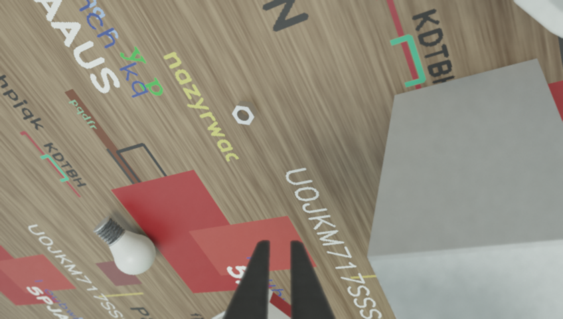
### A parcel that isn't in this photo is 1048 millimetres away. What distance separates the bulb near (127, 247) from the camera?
277 millimetres

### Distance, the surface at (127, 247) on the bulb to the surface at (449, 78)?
213 millimetres

